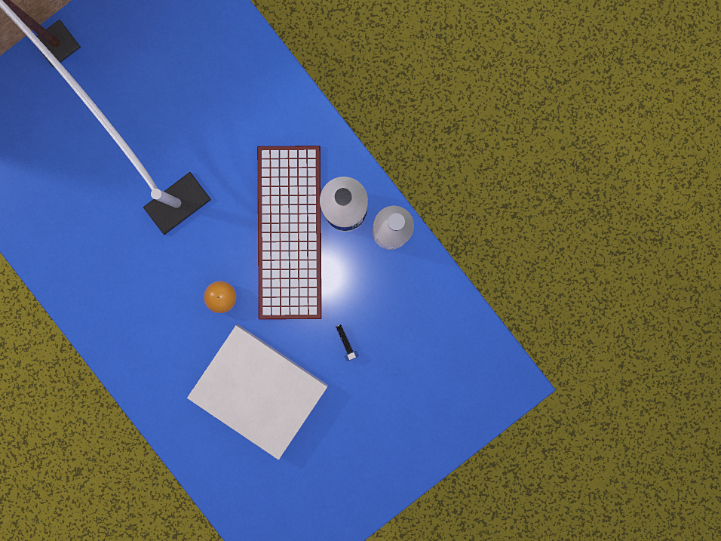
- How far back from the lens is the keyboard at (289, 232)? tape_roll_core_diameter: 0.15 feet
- 6.3 feet.
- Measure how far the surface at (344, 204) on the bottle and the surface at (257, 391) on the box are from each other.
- 1.6 feet.
